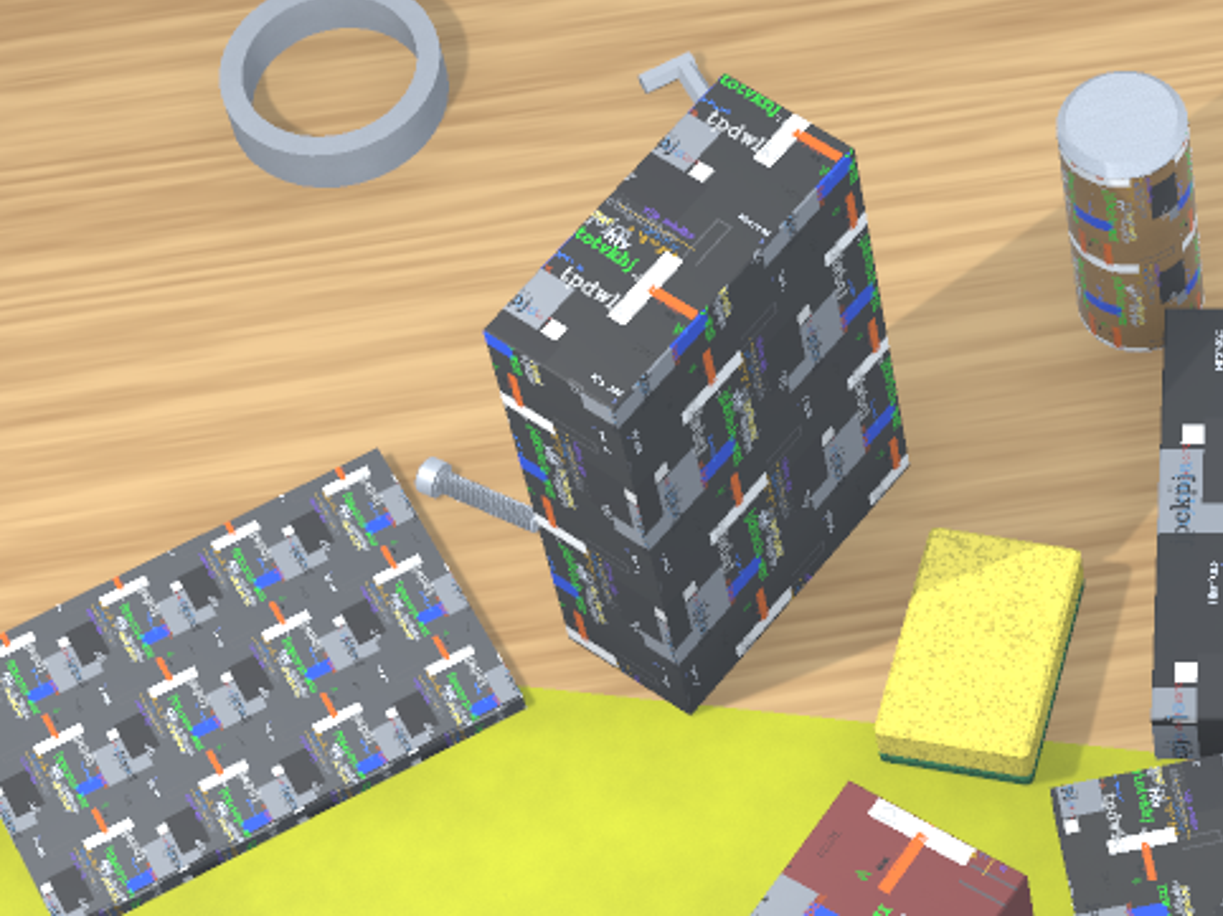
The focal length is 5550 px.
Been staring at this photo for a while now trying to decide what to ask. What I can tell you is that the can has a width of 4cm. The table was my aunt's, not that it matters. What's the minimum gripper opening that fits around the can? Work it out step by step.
Physical size = 4.0 cm (given)
Answer: 4.0 cm
